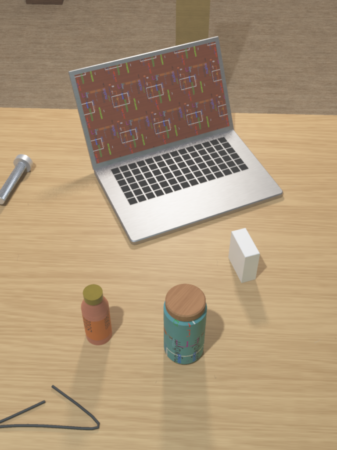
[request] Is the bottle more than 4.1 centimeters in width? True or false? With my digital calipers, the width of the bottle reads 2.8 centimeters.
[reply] False.
